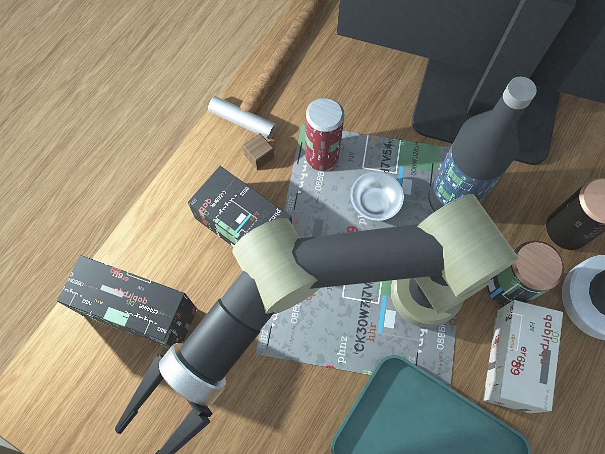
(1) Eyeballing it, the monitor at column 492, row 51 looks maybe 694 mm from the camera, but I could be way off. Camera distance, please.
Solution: 835 mm.
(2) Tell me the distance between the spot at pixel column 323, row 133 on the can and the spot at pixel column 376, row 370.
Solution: 331 mm.
